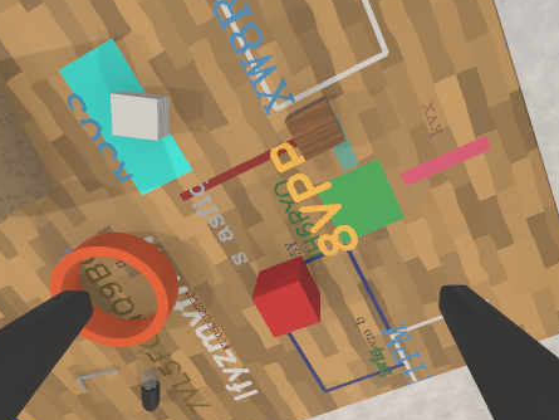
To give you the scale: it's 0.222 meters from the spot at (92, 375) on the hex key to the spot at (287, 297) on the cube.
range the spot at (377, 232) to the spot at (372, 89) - 0.108 meters
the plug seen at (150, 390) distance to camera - 0.361 meters
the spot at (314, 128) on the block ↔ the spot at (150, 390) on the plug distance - 0.283 meters
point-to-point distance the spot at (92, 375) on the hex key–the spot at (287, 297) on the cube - 0.222 meters
